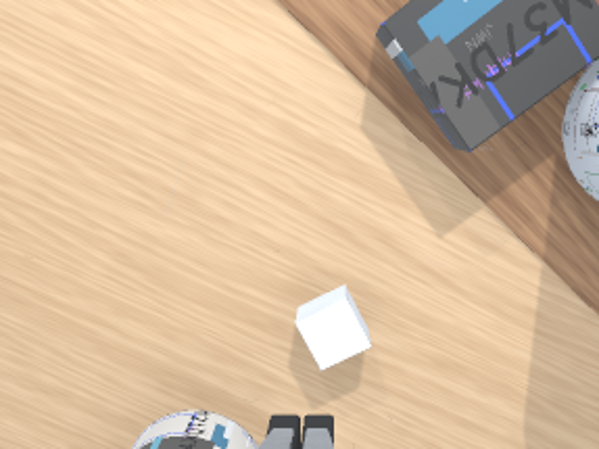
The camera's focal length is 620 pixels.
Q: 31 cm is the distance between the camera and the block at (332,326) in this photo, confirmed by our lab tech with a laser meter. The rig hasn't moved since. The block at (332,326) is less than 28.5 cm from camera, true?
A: No
